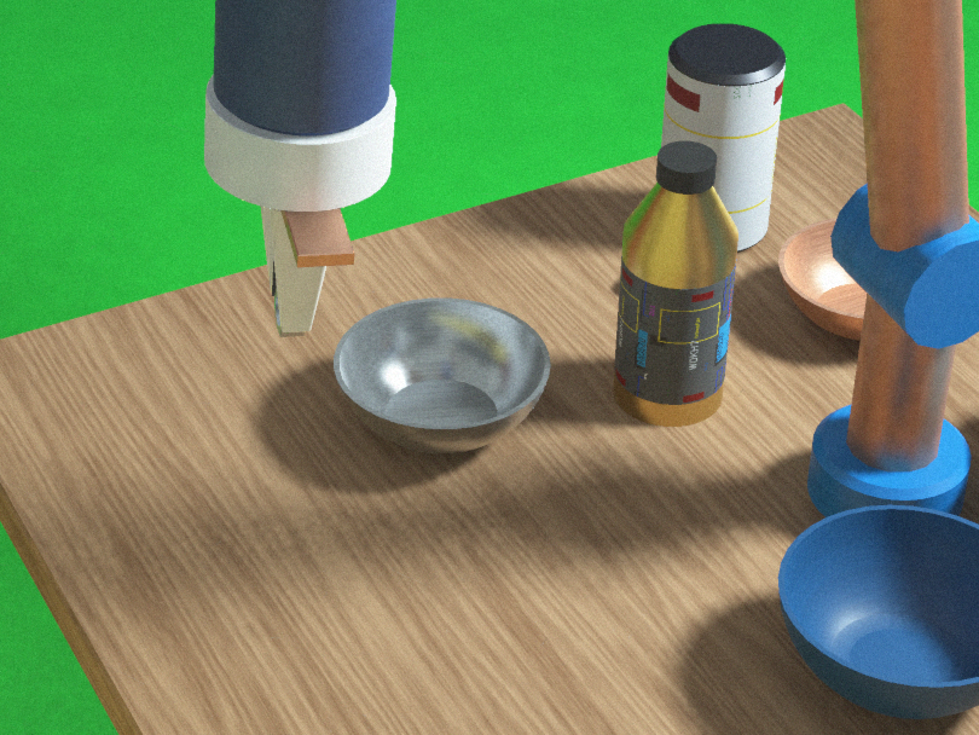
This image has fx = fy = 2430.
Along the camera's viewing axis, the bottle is 1.24 meters out.
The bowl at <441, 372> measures 0.11 meters across.
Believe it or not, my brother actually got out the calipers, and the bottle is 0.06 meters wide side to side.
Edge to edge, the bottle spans 0.06 meters.
